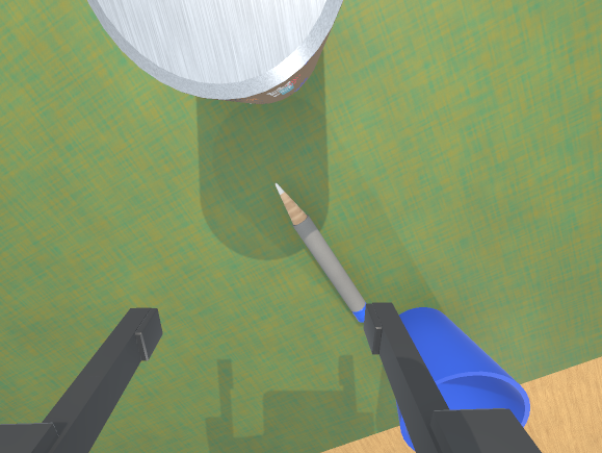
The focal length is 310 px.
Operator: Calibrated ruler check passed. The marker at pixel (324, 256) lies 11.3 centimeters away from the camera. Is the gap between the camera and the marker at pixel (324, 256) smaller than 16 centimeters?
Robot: Yes.
